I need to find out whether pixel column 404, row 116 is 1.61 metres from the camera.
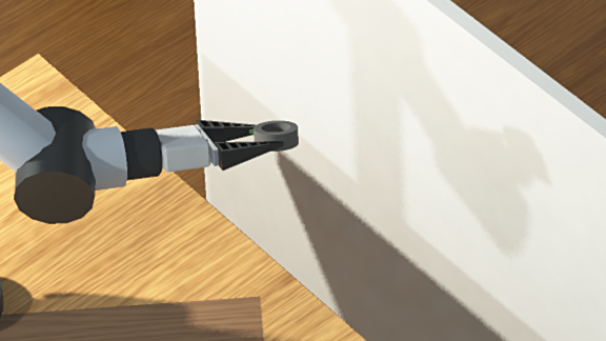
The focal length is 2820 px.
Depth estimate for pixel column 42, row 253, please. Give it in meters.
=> 3.32 metres
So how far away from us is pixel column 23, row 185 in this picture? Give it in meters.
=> 2.95 metres
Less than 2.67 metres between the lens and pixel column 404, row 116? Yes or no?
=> no
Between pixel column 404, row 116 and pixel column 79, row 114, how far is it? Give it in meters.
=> 0.57 metres
